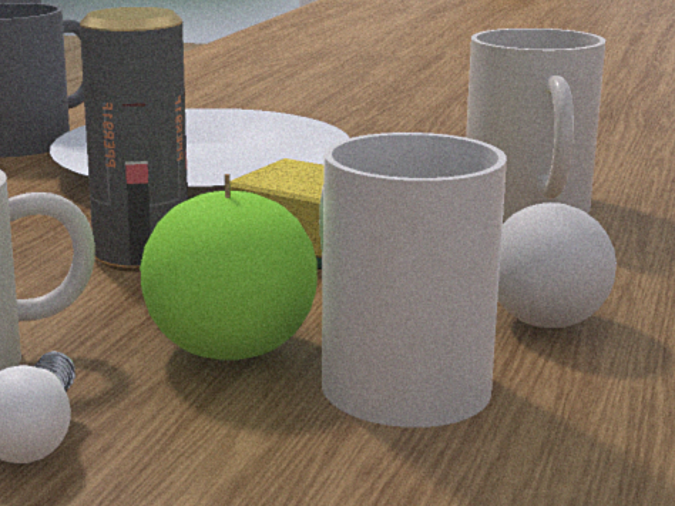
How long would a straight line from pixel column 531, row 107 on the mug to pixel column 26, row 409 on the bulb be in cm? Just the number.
37.3

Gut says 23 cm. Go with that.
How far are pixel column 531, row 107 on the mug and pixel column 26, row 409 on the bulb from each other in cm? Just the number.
37.3

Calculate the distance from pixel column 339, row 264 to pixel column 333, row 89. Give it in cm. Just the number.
61.5

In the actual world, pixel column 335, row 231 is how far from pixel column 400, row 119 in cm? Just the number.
50.4

